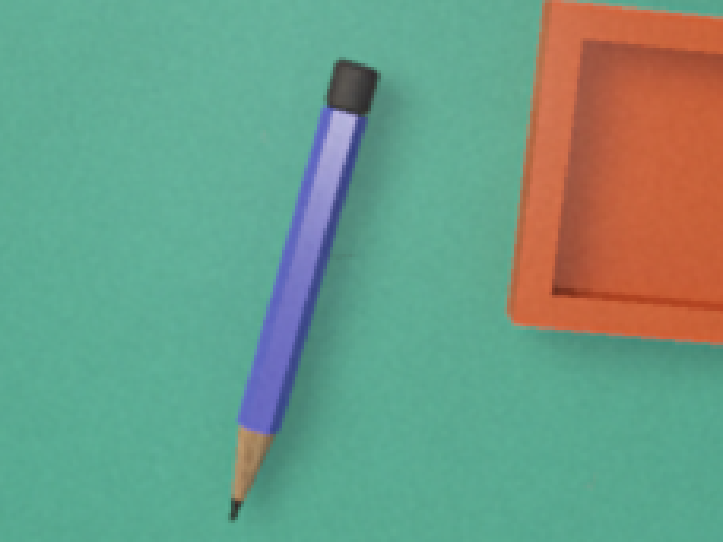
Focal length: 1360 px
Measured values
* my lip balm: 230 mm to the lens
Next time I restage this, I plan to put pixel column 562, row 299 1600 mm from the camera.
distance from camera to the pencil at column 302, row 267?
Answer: roughly 245 mm
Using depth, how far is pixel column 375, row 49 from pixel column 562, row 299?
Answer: roughly 57 mm
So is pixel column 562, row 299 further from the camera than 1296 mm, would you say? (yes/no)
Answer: no
